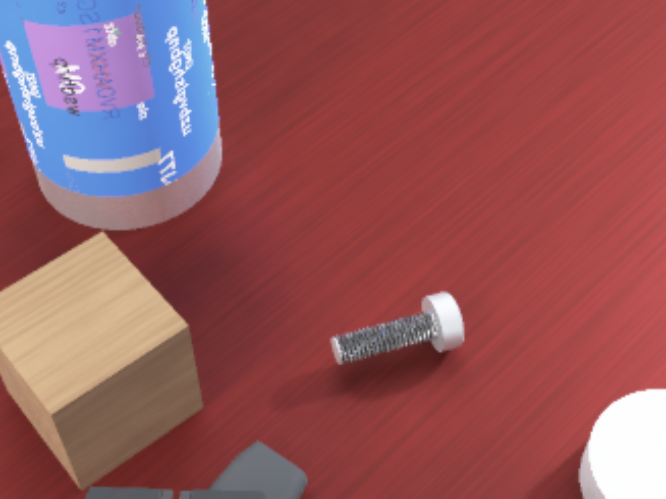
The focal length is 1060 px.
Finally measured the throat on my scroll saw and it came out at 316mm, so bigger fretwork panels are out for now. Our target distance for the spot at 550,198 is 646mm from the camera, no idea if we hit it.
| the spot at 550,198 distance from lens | 323mm |
